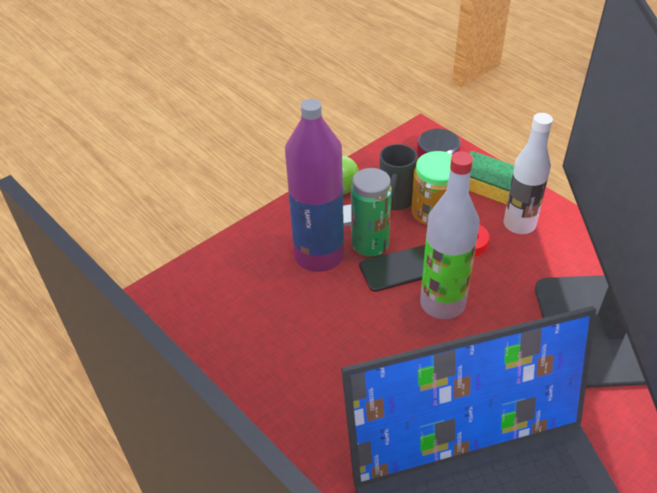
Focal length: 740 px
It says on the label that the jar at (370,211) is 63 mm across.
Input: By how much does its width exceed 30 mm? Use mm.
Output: 33 mm
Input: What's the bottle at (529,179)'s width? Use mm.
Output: approximately 57 mm
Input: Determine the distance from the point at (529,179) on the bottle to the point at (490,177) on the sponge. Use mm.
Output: approximately 143 mm
